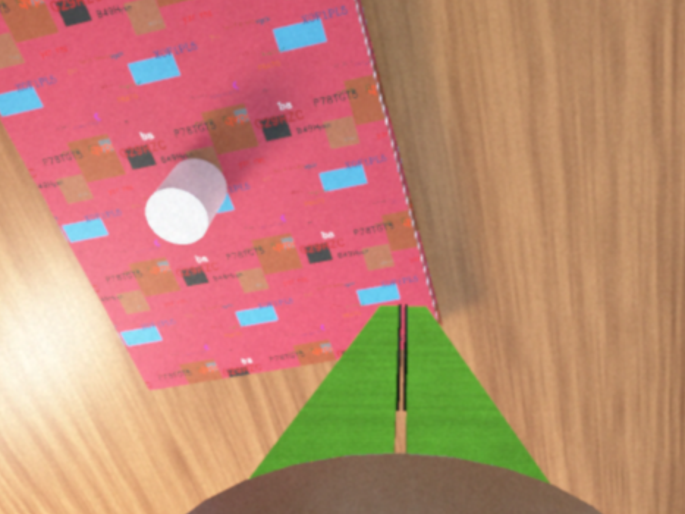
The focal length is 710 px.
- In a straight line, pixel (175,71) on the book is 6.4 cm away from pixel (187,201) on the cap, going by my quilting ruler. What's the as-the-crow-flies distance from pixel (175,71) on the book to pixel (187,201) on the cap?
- 6.4 cm
